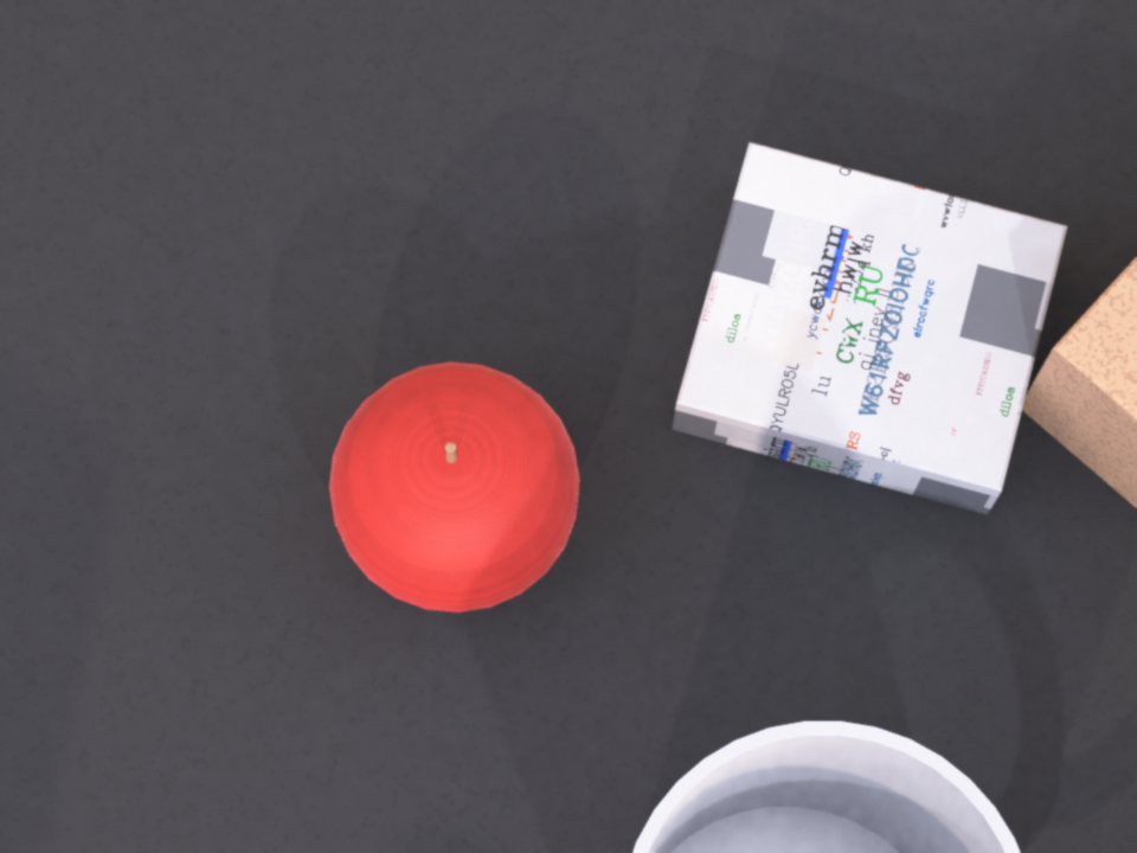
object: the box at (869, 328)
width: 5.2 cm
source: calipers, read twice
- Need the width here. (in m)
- 0.052m
